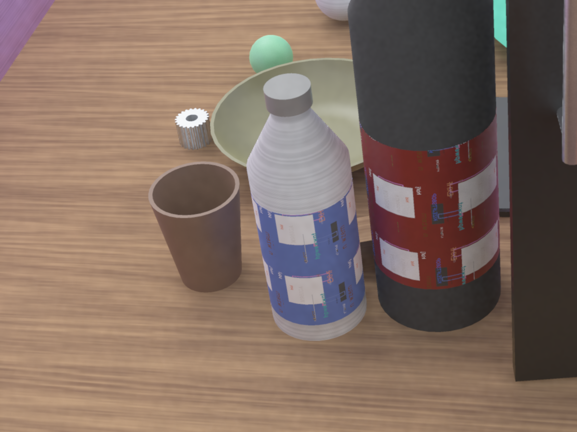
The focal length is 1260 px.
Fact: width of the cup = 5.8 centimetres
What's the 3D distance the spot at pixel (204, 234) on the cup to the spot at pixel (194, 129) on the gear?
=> 19.8 centimetres
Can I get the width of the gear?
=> 2.8 centimetres
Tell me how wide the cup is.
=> 5.8 centimetres
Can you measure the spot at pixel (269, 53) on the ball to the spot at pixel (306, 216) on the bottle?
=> 34.9 centimetres
